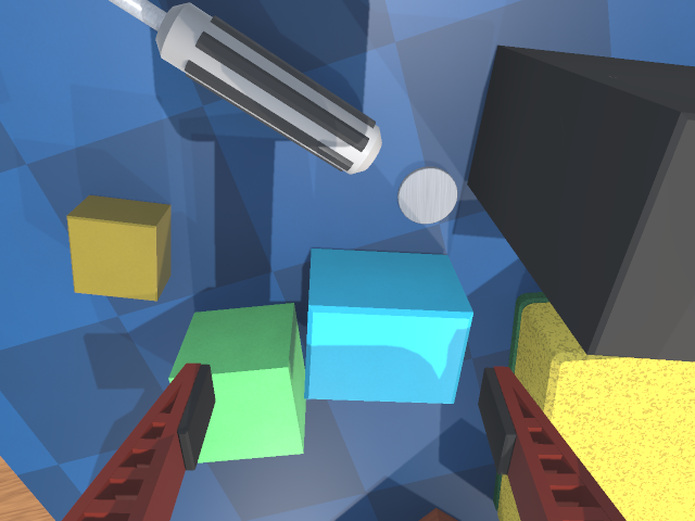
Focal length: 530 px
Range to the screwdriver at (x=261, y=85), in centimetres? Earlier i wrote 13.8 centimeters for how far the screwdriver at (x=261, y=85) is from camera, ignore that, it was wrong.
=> 14
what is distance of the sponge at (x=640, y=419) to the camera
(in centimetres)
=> 17.3
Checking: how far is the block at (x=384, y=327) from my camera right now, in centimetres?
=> 15.2
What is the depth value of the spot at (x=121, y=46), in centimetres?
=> 15.1
